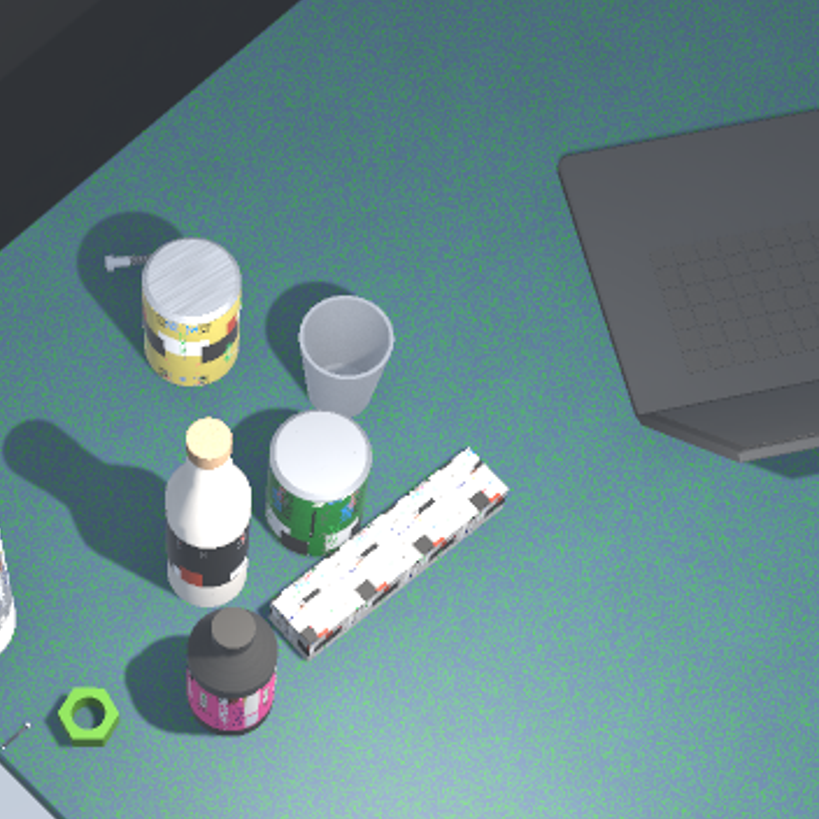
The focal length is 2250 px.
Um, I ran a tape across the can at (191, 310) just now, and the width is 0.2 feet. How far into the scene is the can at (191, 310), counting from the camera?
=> 4.7 feet
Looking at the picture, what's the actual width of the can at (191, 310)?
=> 0.2 feet
